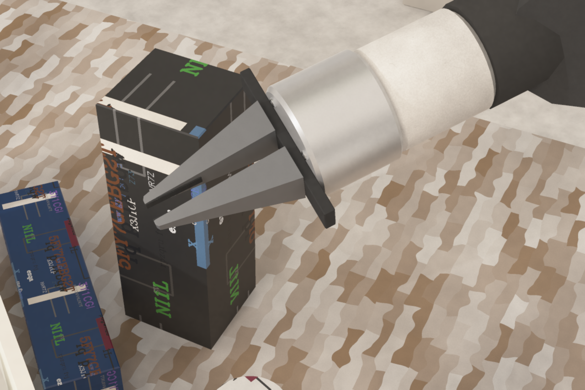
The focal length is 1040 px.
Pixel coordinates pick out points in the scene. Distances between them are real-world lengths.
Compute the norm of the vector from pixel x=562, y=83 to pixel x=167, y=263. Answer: 268 millimetres
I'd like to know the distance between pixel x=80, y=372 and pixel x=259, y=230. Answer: 199 millimetres
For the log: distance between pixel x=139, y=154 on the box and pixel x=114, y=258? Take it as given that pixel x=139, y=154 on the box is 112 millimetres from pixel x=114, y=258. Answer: 112 millimetres
